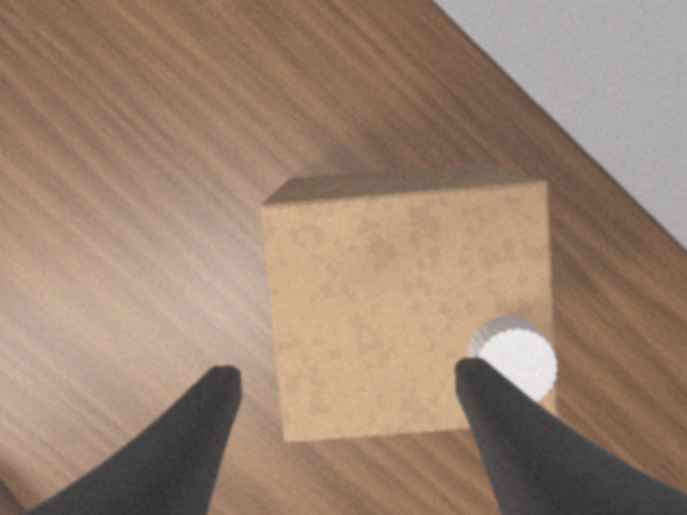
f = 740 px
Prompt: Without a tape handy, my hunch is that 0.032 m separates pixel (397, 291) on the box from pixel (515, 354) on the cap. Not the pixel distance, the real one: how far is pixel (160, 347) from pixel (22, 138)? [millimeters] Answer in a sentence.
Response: The vector from pixel (160, 347) to pixel (22, 138) has a length of 82 millimetres.

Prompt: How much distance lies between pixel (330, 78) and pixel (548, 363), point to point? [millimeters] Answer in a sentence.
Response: The 3D distance between pixel (330, 78) and pixel (548, 363) comes to 121 millimetres.

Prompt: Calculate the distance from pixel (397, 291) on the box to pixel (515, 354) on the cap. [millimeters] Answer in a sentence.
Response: The vector from pixel (397, 291) on the box to pixel (515, 354) on the cap has a length of 29 millimetres.

